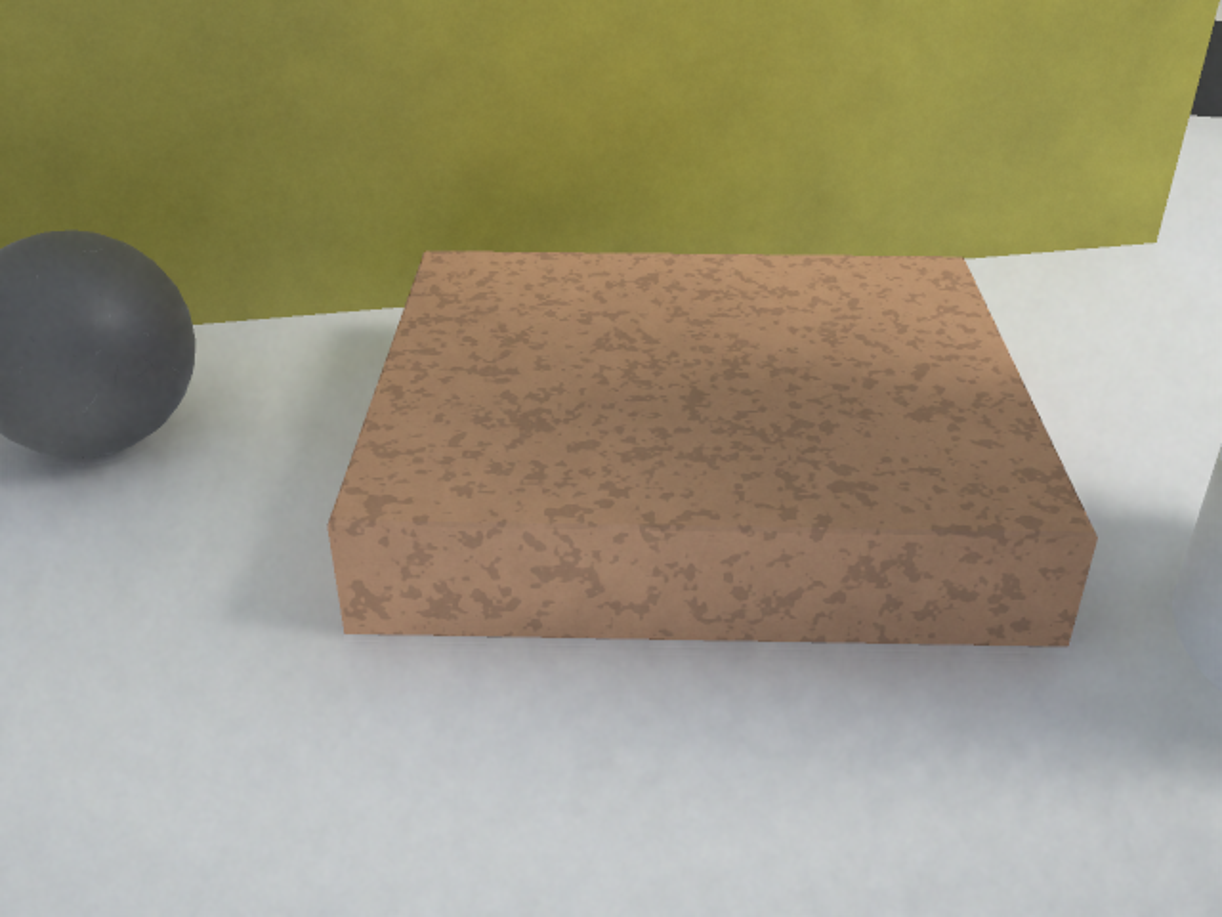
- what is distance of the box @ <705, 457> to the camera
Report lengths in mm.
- 271 mm
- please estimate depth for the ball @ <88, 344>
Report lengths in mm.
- 292 mm
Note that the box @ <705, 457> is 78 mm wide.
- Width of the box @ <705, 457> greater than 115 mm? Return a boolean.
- false
